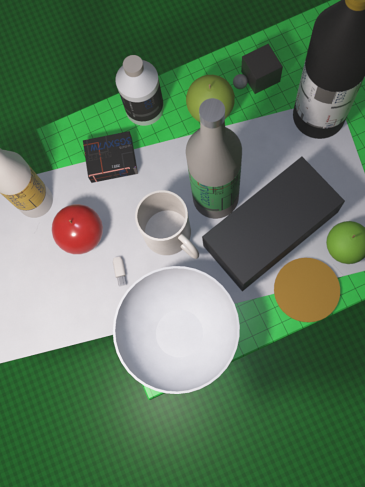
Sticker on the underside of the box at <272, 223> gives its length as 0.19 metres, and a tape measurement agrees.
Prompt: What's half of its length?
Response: 0.095 metres

